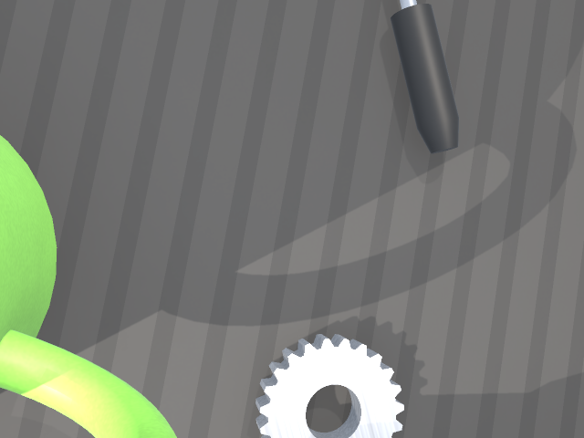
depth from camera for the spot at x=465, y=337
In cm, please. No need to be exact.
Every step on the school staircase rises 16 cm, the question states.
15 cm
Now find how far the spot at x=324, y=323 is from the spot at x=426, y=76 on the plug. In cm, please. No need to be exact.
7 cm
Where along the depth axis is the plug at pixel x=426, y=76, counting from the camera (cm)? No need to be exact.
14 cm
